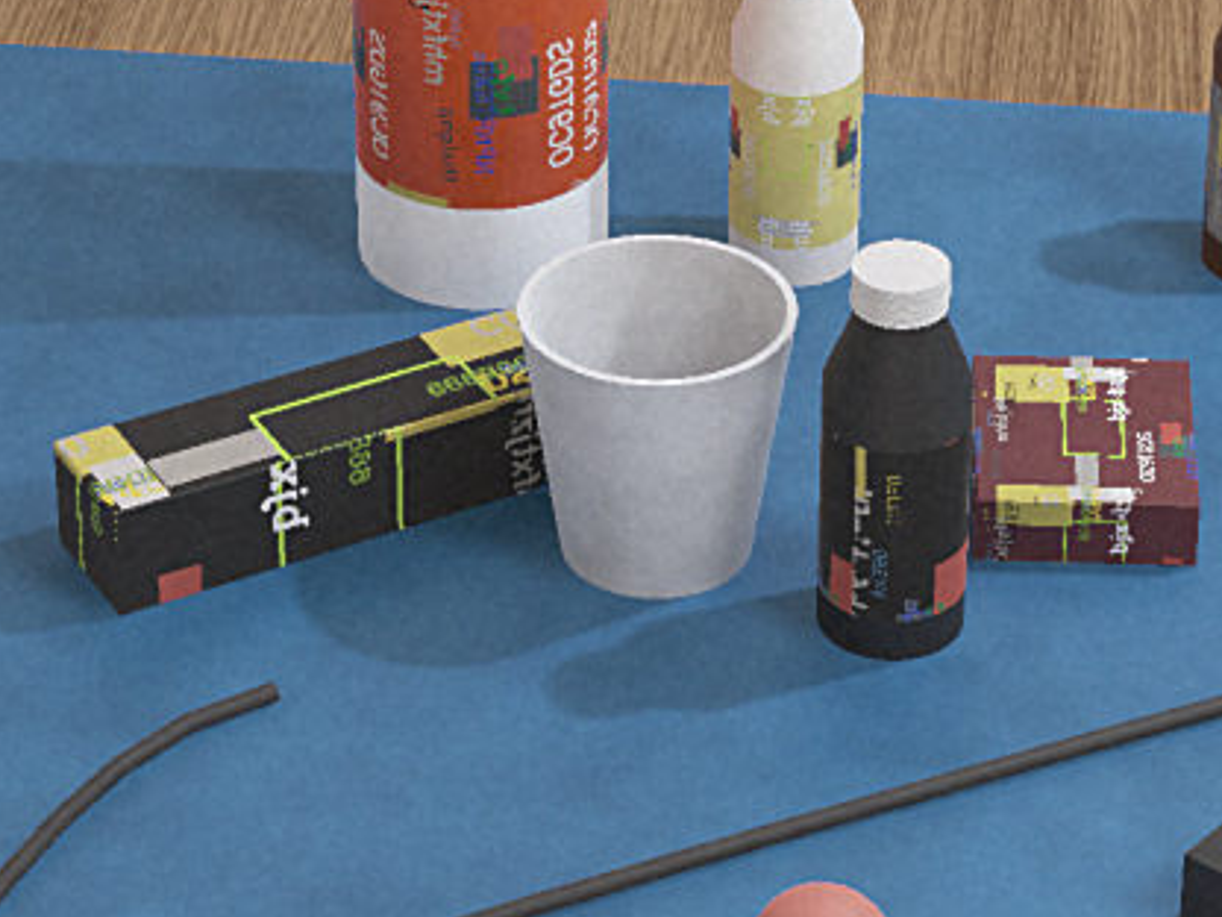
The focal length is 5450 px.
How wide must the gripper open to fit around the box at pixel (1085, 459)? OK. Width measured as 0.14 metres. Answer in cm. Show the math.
Physical size ≈ 14.0 cm, as given
So the width is 14.0 cm.
